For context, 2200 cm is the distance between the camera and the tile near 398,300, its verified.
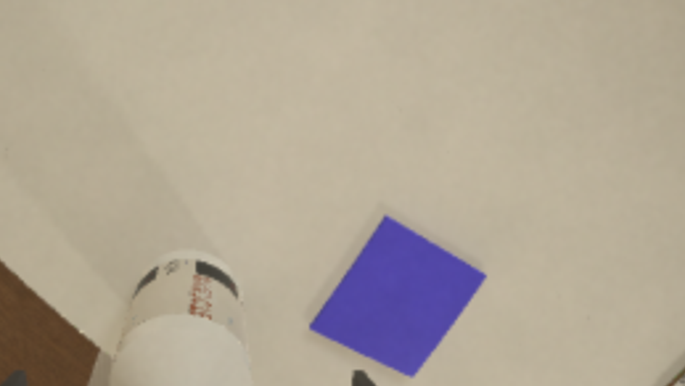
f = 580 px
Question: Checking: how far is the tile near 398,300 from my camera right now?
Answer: I think there's been a mix-up: it looks like 35.4 cm, not 2200 cm.

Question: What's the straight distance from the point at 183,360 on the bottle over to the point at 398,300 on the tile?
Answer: 16.3 cm or so.

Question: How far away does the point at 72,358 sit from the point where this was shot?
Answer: It's 103.3 cm away.

